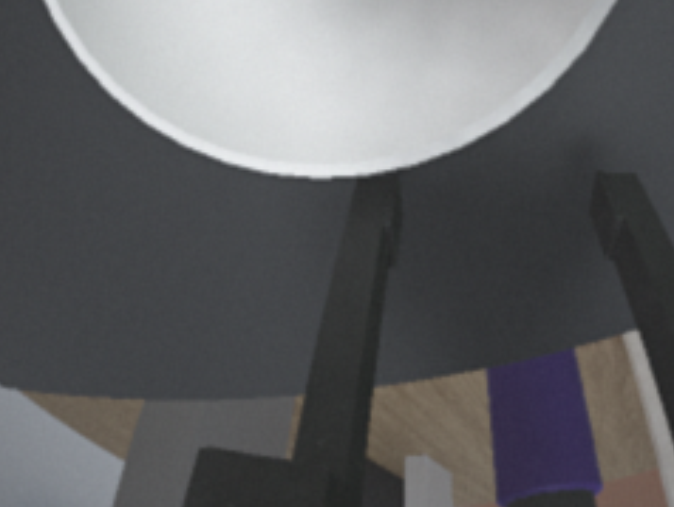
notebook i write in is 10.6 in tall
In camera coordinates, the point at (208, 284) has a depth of 7.8 in.
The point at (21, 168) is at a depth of 6.8 in.
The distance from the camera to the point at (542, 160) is 5 in.
